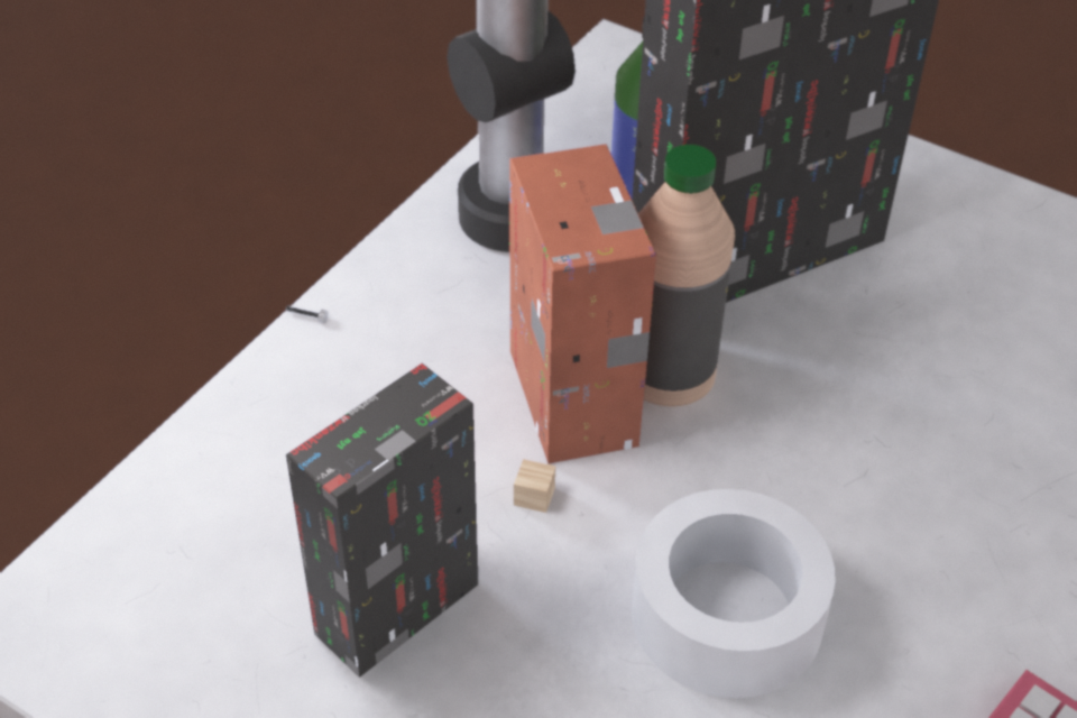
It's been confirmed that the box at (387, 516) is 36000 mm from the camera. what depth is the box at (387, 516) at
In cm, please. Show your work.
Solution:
36000 mm can't be right, so I'll go by the picture.
Actual size ≈ 10.3 cm
Endpoints: (299, 534), (476, 506)
Size in the image = √((476 - 299)² + (534 - 506)²) = 179 px
Focal length ≈ 1590 px
Depth = focal length · actual size / size in the image = 1590 · 10.3 / 179 = 91.5 cm
